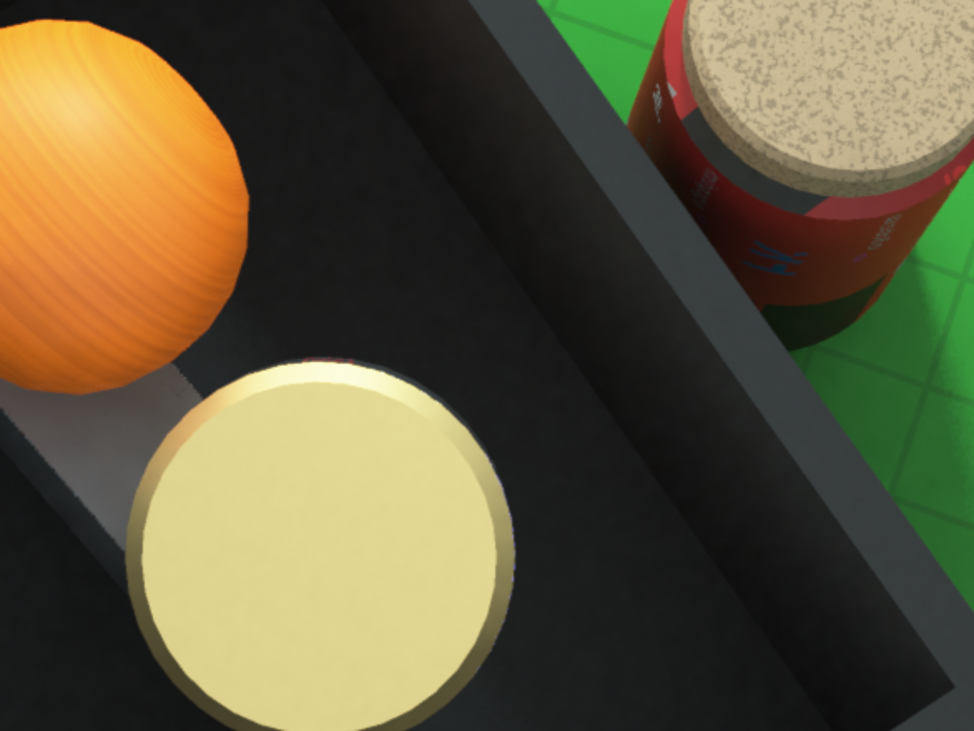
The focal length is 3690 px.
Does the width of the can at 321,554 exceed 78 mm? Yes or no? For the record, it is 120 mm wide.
Yes

